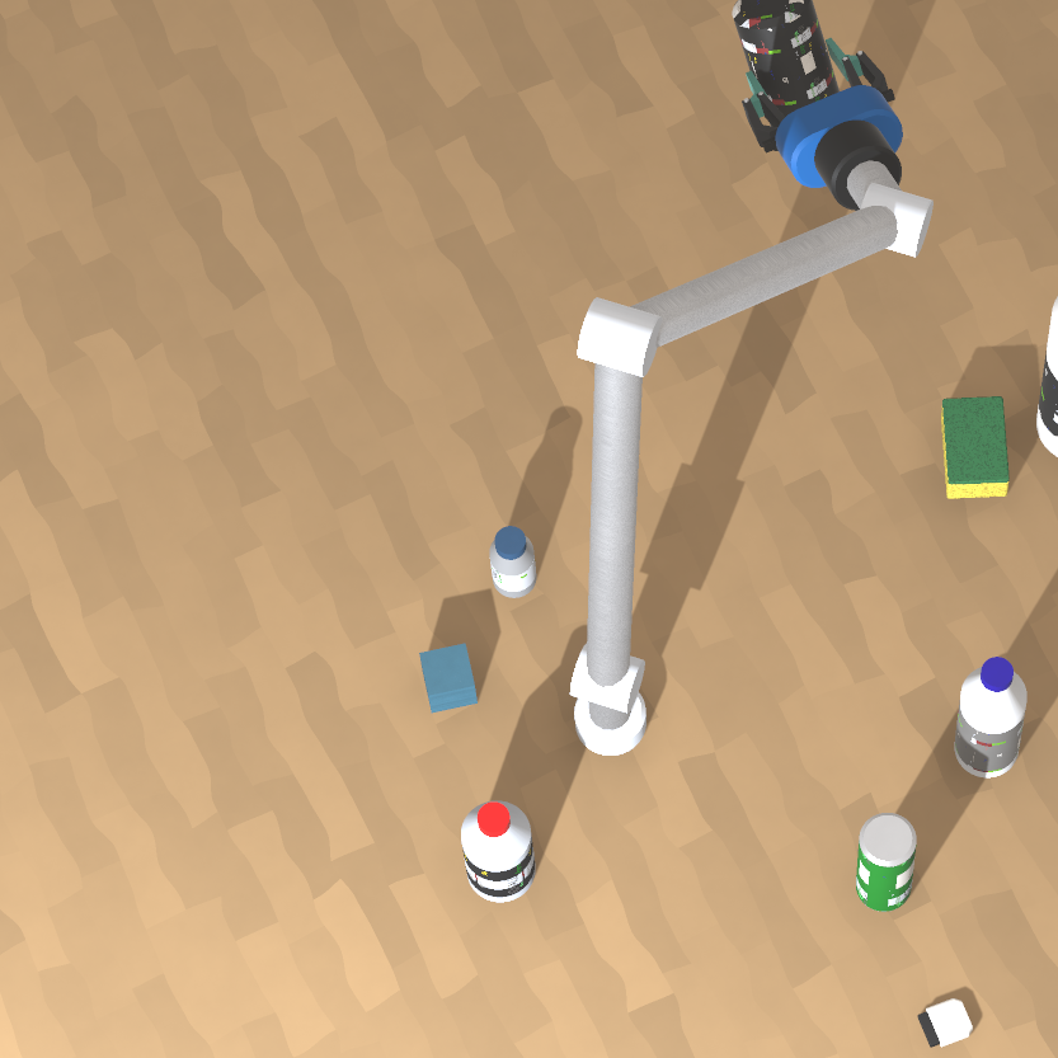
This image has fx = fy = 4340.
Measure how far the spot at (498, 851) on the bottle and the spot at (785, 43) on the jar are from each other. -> roughly 0.79 meters
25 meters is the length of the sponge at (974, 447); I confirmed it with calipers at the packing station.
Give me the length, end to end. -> Roughly 0.1 meters. The 25 meters figure must have the wrong number or unit.
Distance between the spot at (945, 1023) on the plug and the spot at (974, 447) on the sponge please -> roughly 0.58 meters
